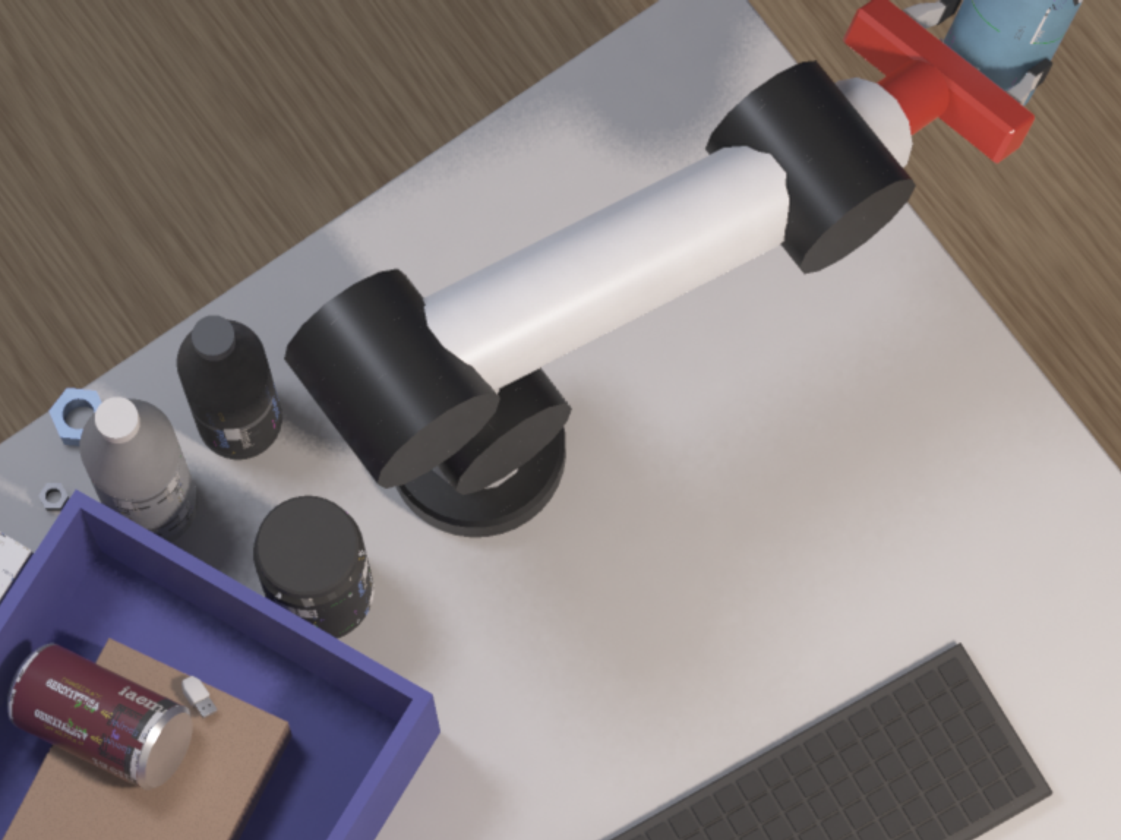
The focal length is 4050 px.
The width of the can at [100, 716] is 0.07 m.
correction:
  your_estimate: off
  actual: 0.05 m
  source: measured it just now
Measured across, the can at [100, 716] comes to 0.05 m.
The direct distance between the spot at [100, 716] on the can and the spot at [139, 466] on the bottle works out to 0.14 m.
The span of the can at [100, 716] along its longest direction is 0.1 m.
